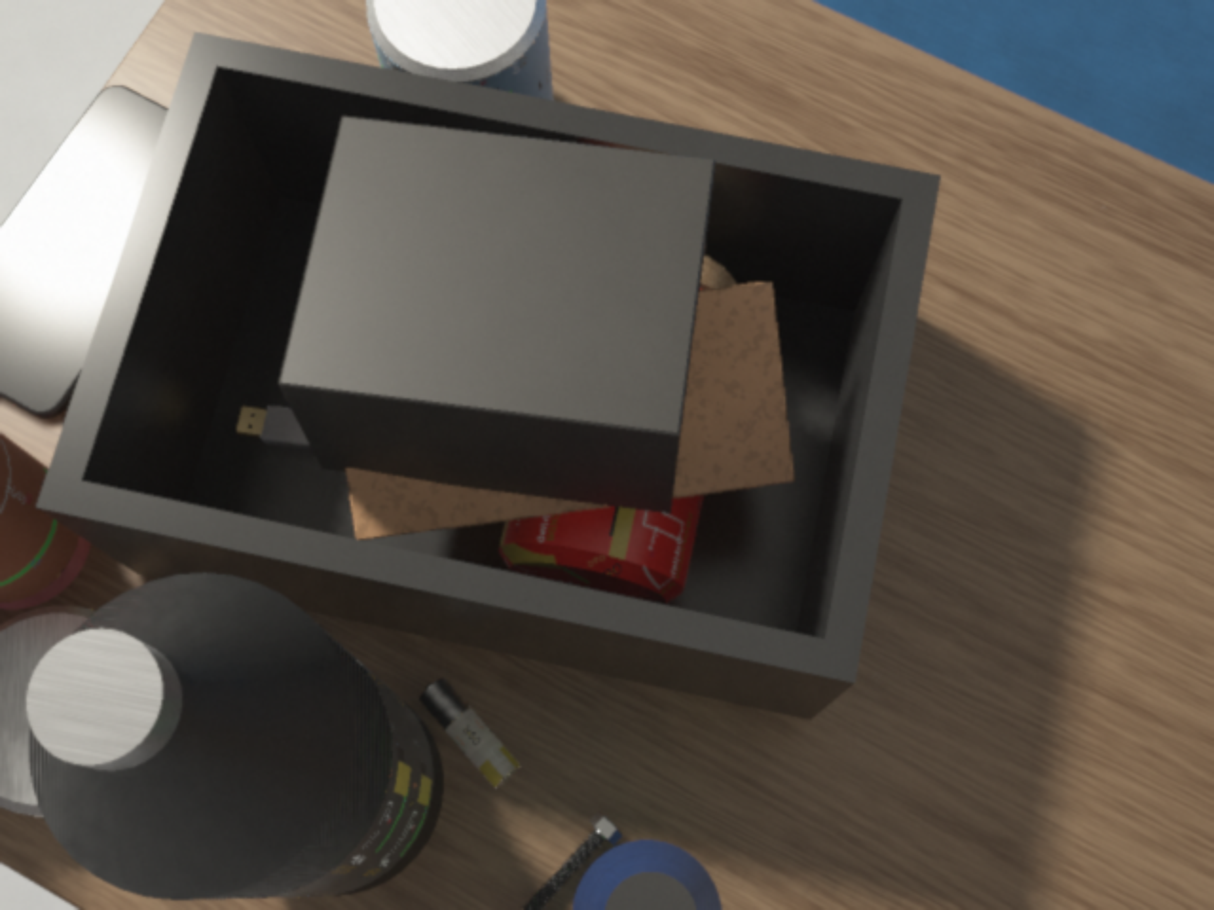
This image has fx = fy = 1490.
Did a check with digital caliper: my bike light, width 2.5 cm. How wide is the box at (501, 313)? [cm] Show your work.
Depth ≈ 50.9 cm
Opposite edges: (303, 286), (692, 336)
Size in the image = √((692 − 303)² + (336 − 286)²) = 392 px
Physical size = depth × size in the image ÷ focal length = 50.9 × 392 ÷ 1490 = 13.4 cm
